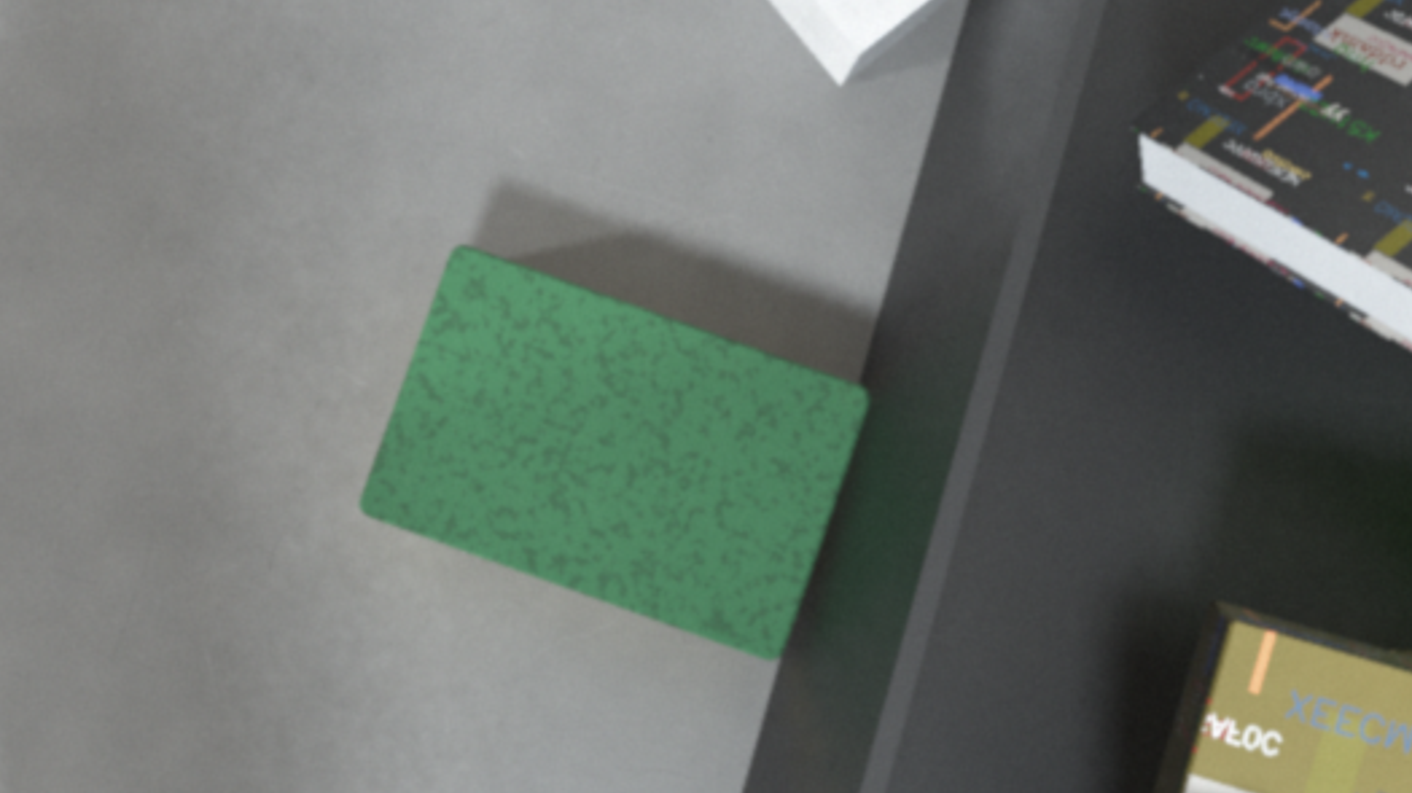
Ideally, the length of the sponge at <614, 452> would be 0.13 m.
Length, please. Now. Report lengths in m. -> 0.11
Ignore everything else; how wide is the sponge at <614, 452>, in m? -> 0.07
